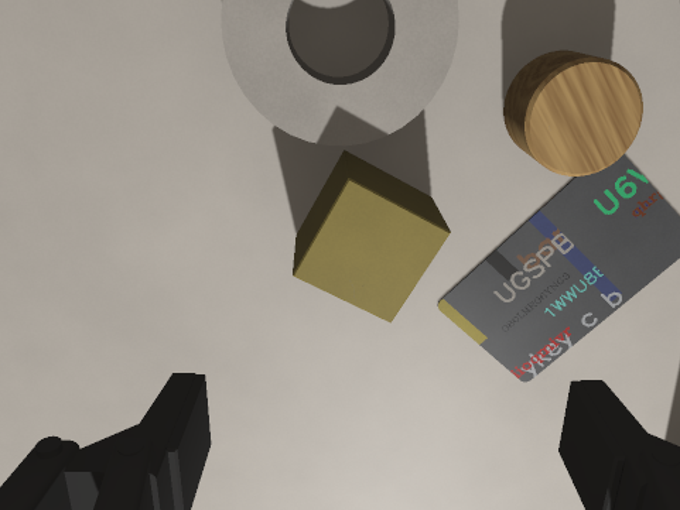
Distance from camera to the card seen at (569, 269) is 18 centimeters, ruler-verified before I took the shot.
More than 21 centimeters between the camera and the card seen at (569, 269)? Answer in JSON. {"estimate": false}
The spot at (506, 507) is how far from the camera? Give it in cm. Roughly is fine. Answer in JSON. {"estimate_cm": 22}
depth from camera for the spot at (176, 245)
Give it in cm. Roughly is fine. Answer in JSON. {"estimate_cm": 17}
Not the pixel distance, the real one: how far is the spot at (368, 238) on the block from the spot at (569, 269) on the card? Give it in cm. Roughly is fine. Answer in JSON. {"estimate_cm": 7}
